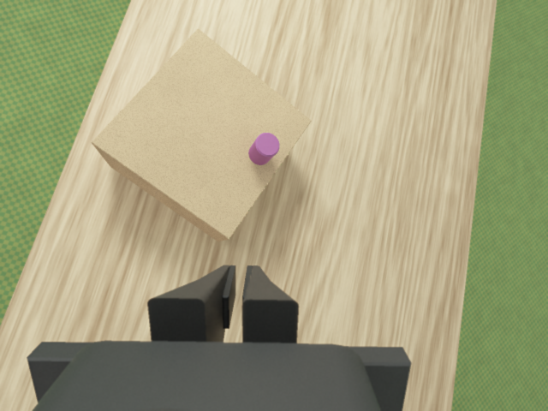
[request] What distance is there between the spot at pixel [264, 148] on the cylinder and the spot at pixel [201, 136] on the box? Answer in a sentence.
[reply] Taking depth into account, the spot at pixel [264, 148] on the cylinder and the spot at pixel [201, 136] on the box are 0.072 m apart.
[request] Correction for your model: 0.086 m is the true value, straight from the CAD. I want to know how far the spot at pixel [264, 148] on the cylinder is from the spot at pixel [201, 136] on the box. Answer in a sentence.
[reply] Measured point to point, the spot at pixel [264, 148] on the cylinder and the spot at pixel [201, 136] on the box are 0.086 m apart.
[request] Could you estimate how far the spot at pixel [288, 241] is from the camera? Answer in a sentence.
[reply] In camera coordinates, the spot at pixel [288, 241] has a depth of 0.543 m.
